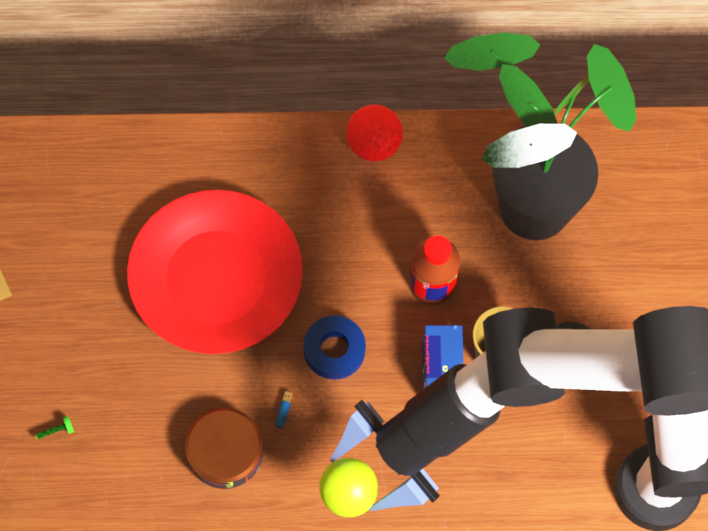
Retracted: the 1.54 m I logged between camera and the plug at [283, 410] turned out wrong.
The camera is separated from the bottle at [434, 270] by 1.98 m.
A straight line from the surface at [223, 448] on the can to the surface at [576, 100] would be 0.9 m long.
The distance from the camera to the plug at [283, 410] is 2 m.
